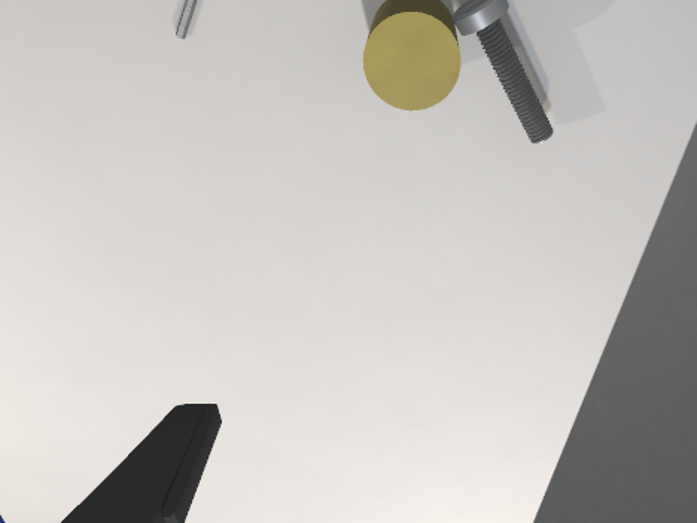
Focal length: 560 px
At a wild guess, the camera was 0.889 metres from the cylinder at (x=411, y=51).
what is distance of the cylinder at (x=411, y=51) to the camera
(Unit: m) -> 0.282 metres
